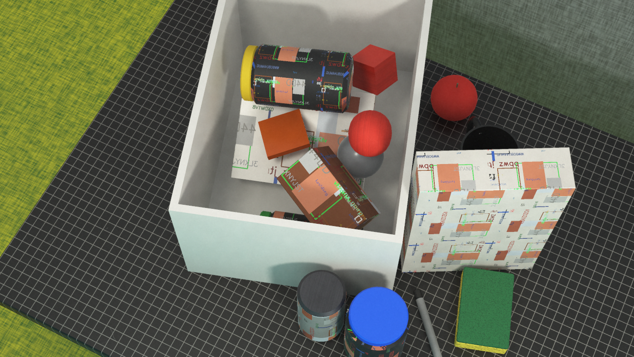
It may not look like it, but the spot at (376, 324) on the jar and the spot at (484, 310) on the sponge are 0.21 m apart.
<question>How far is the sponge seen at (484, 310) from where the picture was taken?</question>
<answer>roughly 1.49 m</answer>
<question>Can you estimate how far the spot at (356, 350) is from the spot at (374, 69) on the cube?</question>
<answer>roughly 0.42 m</answer>
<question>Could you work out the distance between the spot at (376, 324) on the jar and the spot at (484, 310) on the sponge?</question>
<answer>0.21 m</answer>
